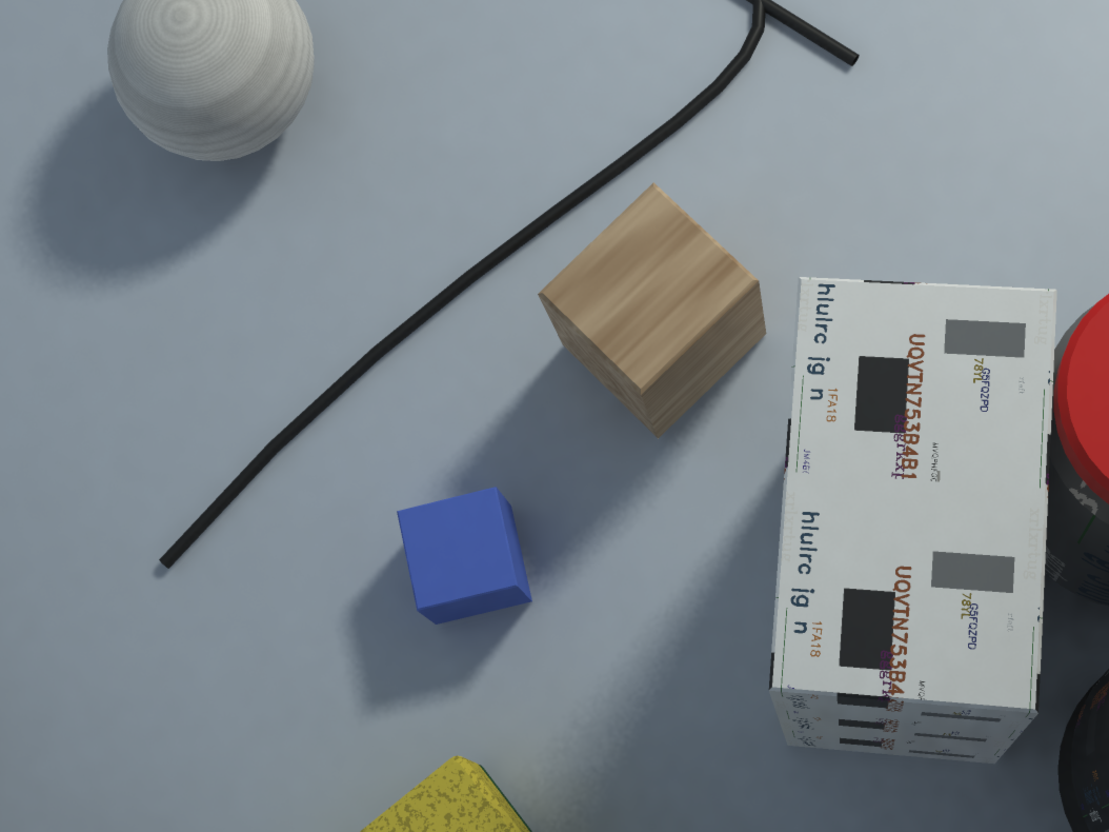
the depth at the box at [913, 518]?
19.6 in

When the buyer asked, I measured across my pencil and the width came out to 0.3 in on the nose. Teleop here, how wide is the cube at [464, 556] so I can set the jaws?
1.4 in

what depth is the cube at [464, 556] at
25.3 in

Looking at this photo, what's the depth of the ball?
26 in

